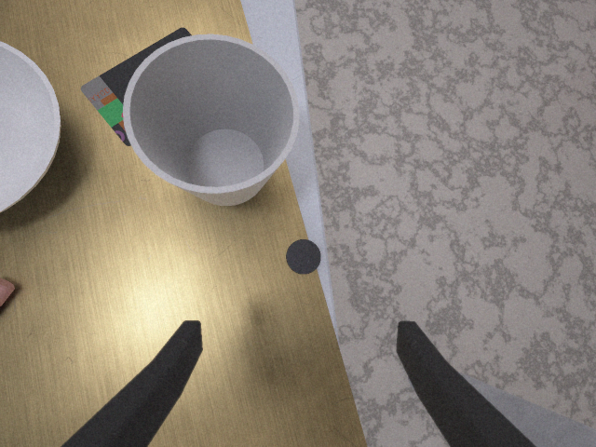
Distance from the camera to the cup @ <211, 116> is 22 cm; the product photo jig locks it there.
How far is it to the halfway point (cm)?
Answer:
11 centimeters
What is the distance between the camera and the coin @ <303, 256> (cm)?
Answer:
22.8 centimeters
